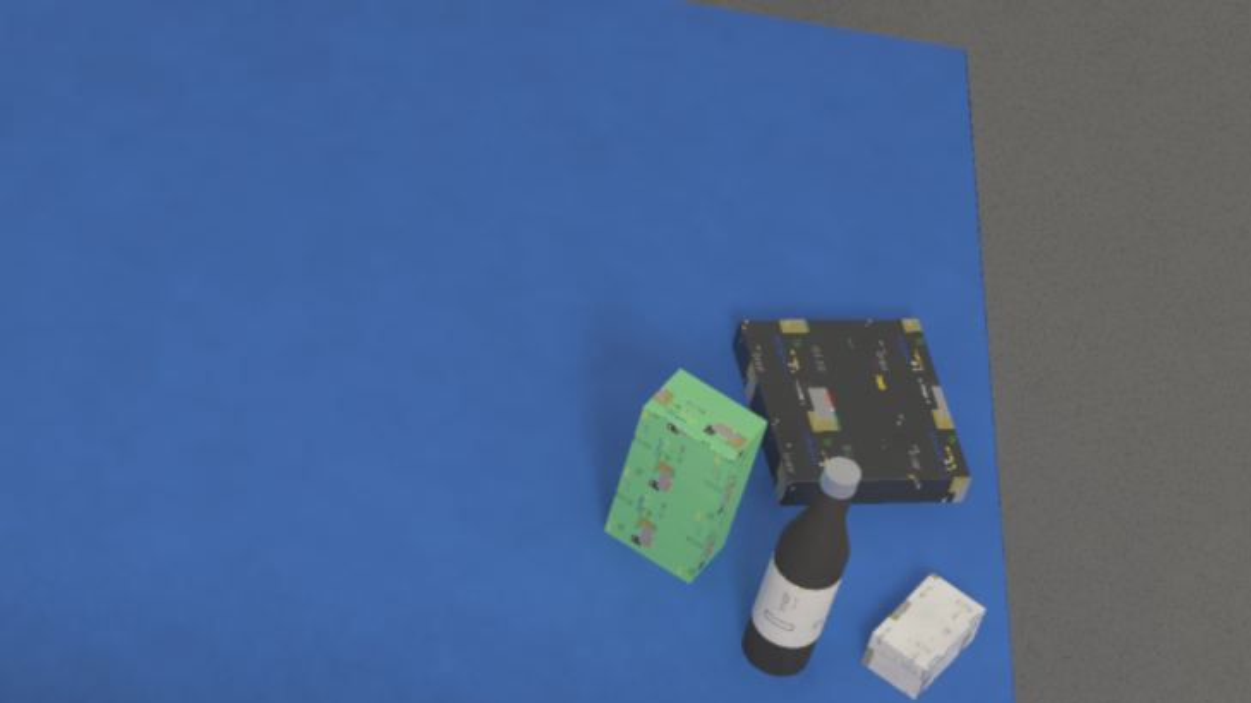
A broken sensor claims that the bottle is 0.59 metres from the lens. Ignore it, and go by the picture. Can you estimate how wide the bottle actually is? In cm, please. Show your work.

Depth ≈ 352.1 cm
Edge pixels: (774, 554), (840, 578)
Span in pixels = √((840 − 774)² + (578 − 554)²) = 70 px
Focal length ≈ 4280 px
Real span = depth × span in pixels / focal length = 352.1 × 70 / 4280 = 5.8 cm
